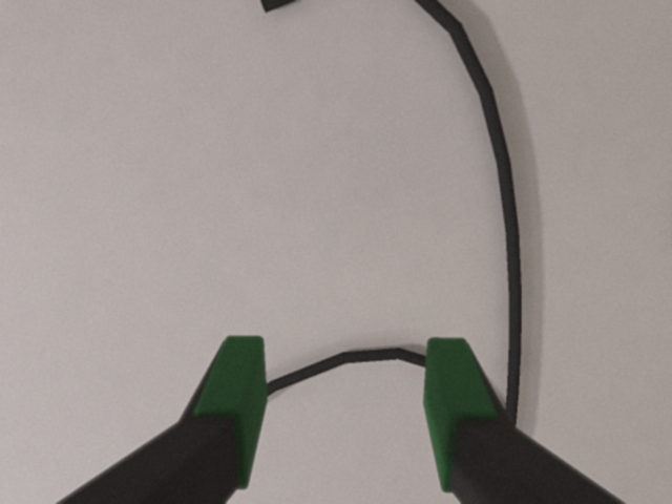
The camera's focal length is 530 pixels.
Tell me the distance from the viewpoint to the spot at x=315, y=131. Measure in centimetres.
approximately 15.7 cm

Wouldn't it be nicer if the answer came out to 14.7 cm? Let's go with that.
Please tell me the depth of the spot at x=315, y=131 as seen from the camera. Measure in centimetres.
approximately 15.7 cm

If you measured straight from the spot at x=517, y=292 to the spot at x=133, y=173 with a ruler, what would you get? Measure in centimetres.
approximately 12.7 cm

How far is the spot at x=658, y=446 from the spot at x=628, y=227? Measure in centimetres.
approximately 9.1 cm

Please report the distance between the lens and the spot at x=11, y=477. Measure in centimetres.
approximately 20.8 cm

